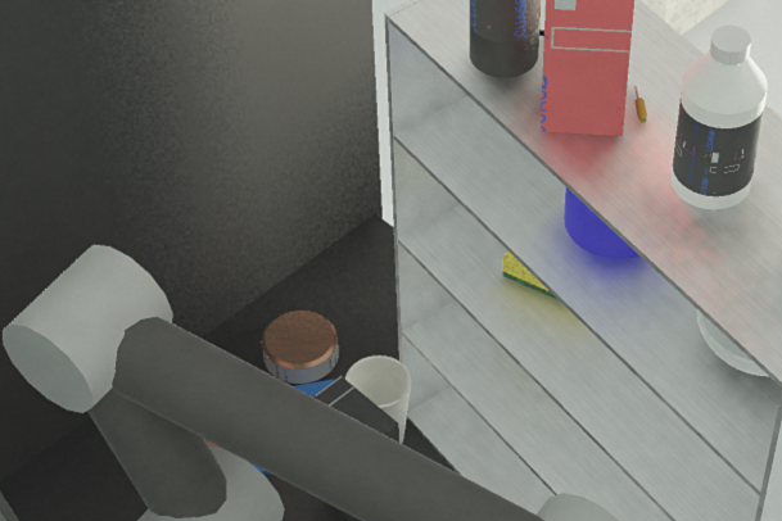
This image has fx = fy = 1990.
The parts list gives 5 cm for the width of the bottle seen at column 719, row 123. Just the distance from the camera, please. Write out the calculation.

Actual size ≈ 5.0 cm, as given
Endpoints: (678, 112), (760, 122)
Apparent size = √((760 − 678)² + (122 − 112)²) = 83 px
Distance = focal length × actual size / apparent size = 1990 × 5.0 / 83 = 119.9 cm
